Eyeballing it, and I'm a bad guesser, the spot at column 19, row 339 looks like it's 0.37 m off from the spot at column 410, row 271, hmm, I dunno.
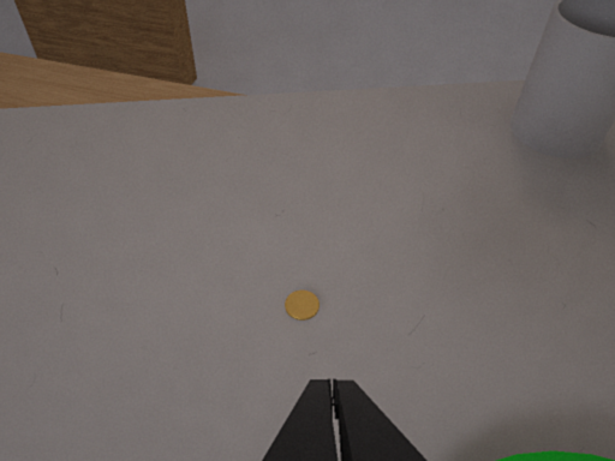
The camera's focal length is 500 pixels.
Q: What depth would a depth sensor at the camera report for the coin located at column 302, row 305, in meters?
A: roughly 0.278 m
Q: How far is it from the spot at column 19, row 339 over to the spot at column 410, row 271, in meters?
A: roughly 0.216 m
